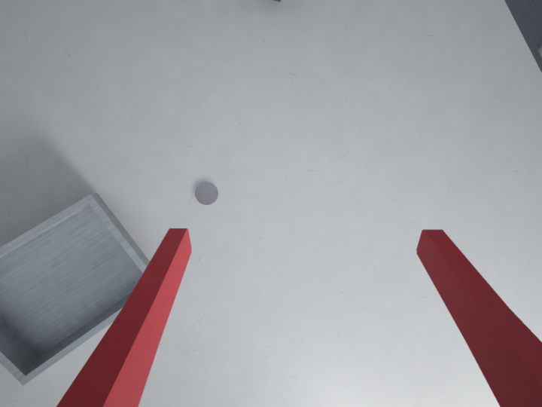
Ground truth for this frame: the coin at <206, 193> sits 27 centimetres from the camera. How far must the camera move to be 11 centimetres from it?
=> 16 centimetres.
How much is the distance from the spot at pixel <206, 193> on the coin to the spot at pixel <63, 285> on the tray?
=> Roughly 13 centimetres.
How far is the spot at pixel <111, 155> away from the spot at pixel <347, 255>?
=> Roughly 24 centimetres.
